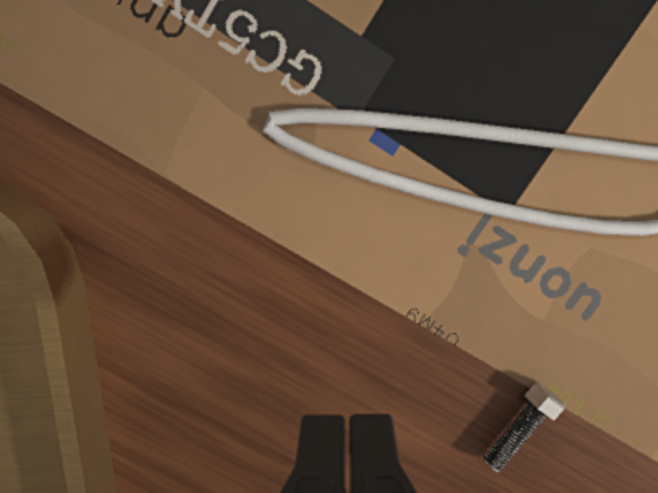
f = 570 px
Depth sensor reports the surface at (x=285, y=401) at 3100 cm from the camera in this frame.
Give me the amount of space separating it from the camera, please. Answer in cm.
About 16 cm, going by the photo. Is 3100 cm a typo?

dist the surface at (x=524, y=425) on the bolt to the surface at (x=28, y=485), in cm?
13.9 cm

